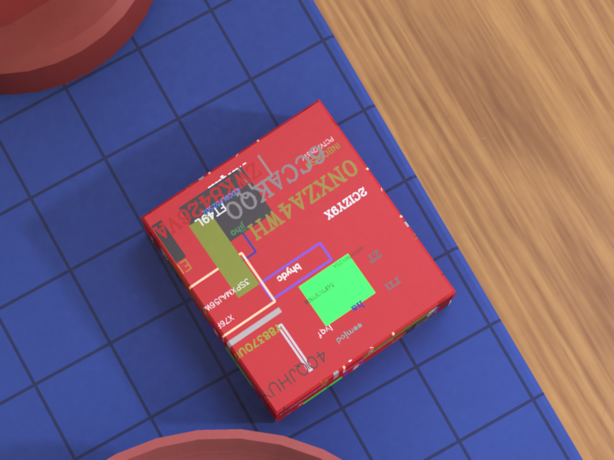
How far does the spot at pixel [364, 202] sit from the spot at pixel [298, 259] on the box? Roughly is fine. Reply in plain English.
About 0.03 meters.

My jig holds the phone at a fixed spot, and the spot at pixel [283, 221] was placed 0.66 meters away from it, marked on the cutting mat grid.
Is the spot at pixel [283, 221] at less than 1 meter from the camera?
Yes

